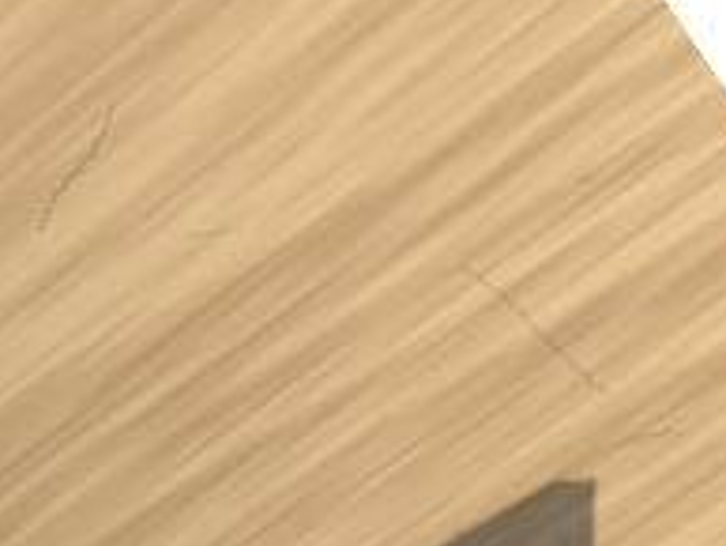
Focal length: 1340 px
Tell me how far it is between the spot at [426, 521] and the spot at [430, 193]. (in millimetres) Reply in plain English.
Between the spot at [426, 521] and the spot at [430, 193], the distance is 68 mm.
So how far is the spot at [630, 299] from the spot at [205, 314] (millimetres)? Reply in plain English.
A straight line from the spot at [630, 299] to the spot at [205, 314] would be 81 mm long.
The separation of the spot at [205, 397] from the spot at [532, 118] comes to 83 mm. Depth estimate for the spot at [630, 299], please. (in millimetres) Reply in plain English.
Seen from the camera, the spot at [630, 299] lies at a depth of 256 mm.
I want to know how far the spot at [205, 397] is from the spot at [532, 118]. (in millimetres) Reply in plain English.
A string stretched from the spot at [205, 397] to the spot at [532, 118] would measure 83 mm.
